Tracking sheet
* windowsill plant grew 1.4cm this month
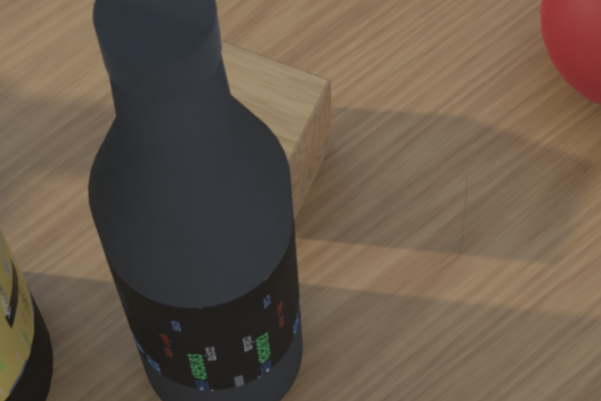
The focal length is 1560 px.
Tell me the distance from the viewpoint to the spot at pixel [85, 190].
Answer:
61.7cm
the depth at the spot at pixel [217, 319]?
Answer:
48cm
